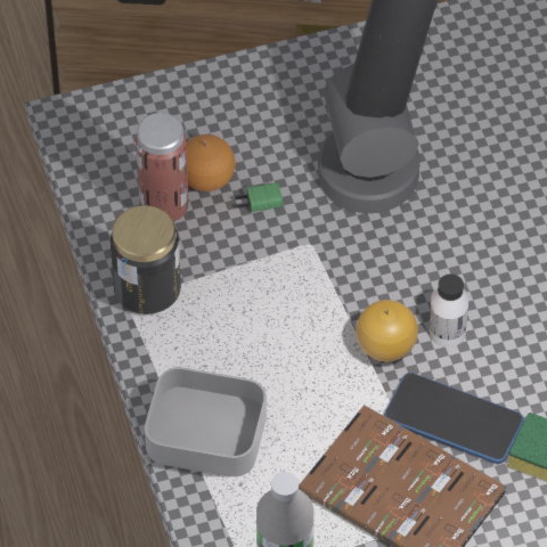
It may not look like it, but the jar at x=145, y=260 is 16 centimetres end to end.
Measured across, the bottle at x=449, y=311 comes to 5 centimetres.
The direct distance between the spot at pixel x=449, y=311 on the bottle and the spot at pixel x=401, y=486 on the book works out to 26 centimetres.
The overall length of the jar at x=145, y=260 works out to 16 centimetres.
